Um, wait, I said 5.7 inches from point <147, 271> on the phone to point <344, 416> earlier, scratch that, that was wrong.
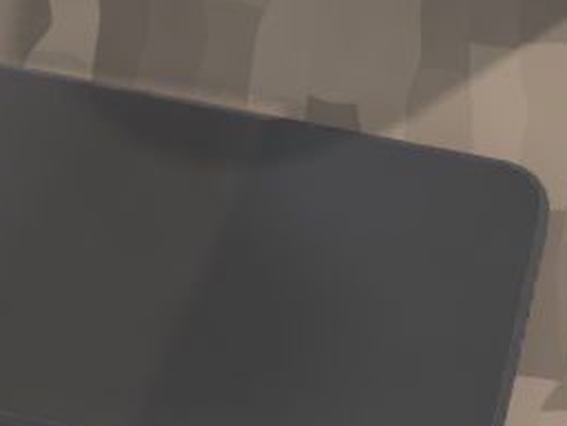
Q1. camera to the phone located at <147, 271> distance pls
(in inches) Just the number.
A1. 32.4

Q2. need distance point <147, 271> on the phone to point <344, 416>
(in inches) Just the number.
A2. 2

